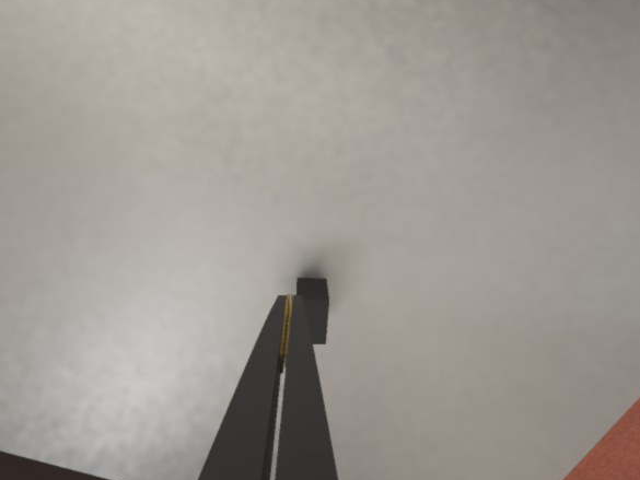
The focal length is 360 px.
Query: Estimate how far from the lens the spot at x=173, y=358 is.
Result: 287 millimetres.
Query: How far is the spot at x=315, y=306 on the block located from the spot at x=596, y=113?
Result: 221 millimetres.
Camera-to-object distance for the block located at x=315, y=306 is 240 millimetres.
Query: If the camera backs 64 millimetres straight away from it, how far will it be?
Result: 304 millimetres.
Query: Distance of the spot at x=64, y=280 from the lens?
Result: 261 millimetres.
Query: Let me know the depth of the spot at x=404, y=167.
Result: 243 millimetres.
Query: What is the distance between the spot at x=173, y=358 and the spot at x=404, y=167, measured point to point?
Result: 229 millimetres.
